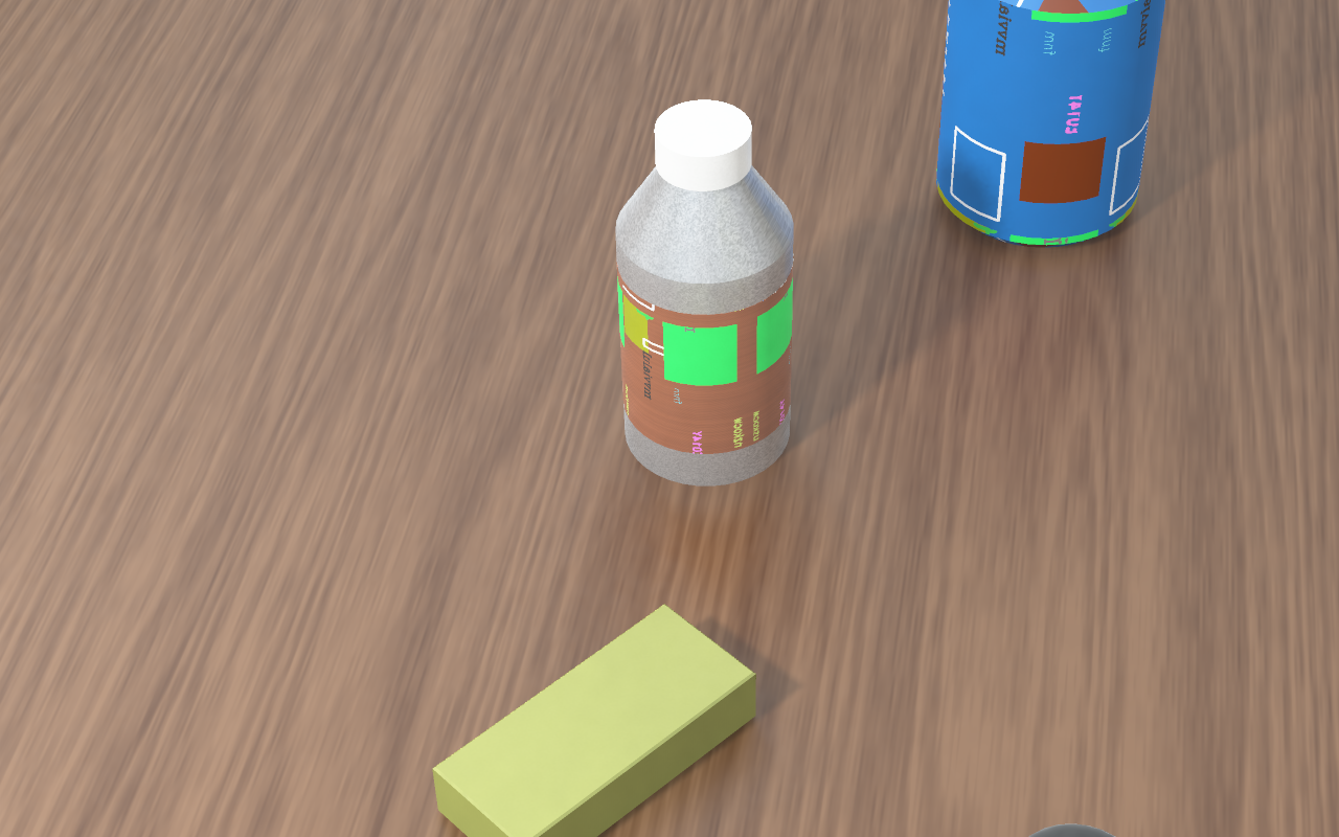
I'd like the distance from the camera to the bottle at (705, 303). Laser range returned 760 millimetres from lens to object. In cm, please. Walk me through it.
Depth ≈ 76.0 cm, as given
There's nothing to calculate: the depth is 76.0 cm.
